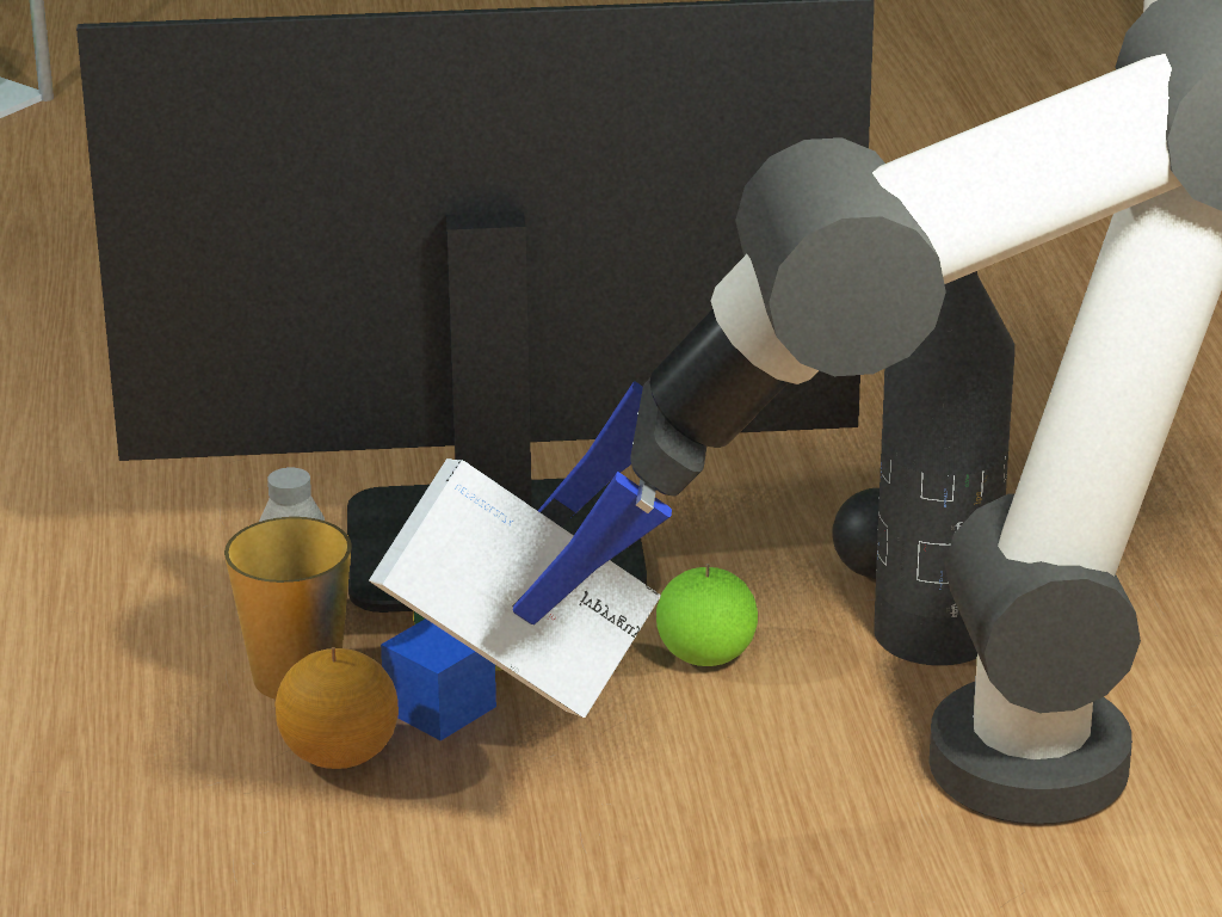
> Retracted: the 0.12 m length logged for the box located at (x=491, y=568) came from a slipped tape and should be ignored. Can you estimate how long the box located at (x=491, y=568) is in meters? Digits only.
0.16
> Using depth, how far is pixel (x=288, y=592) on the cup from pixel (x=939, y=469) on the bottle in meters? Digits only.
0.45
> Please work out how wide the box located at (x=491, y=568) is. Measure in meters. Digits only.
0.09
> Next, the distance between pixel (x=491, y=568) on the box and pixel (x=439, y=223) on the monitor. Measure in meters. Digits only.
0.35
